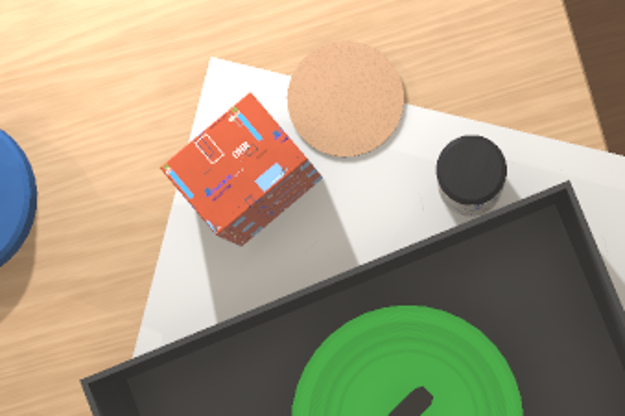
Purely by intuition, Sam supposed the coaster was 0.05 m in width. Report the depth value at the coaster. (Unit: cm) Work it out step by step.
Real size ≈ 9.3 cm
Edge pixels: (288, 98), (402, 98)
Size in the image = 402 - 288 = 114 px
Focal length ≈ 1980 px
Distance from the camera = focal length * real size / size in the image = 1980 * 9.3 / 114 = 161.5 cm
